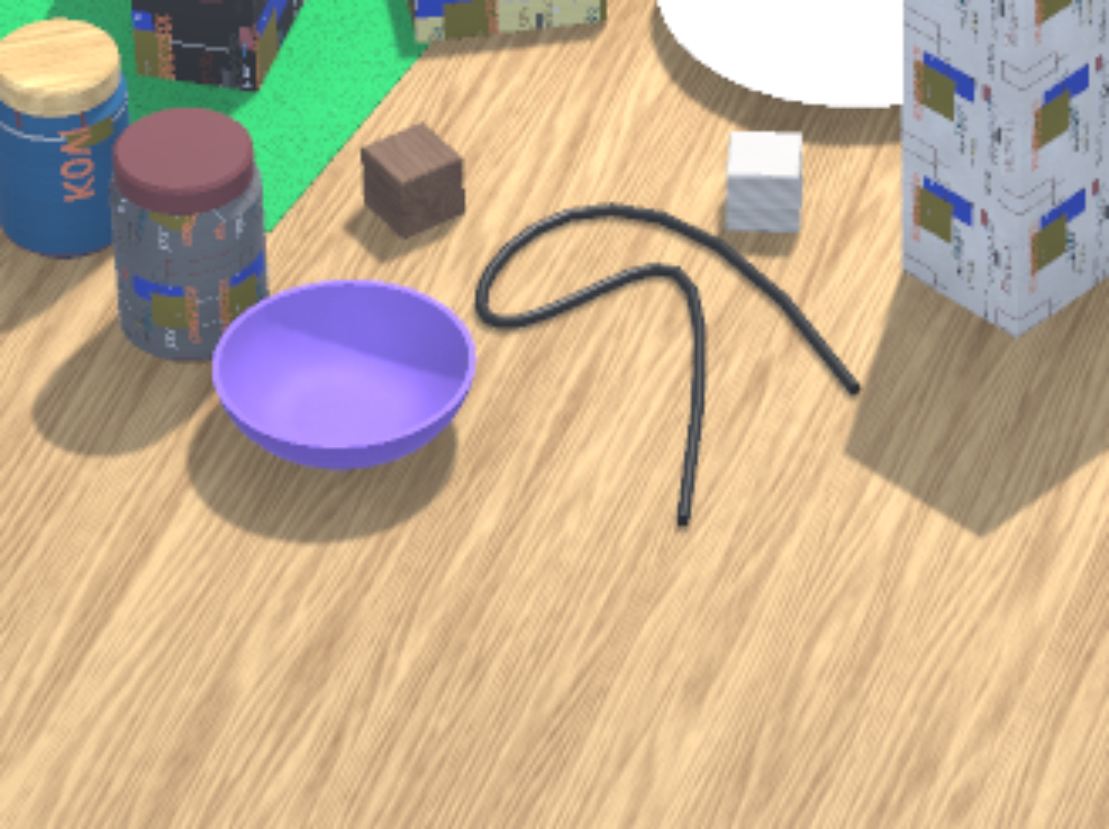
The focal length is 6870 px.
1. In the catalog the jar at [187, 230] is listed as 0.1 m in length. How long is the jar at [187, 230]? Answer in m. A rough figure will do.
Using the given value, 0.1 m.
